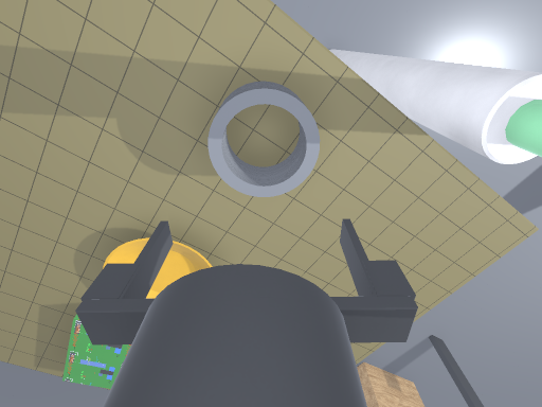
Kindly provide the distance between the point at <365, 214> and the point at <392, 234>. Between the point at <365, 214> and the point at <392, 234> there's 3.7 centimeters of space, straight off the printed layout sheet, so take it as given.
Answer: 3.7 centimeters.
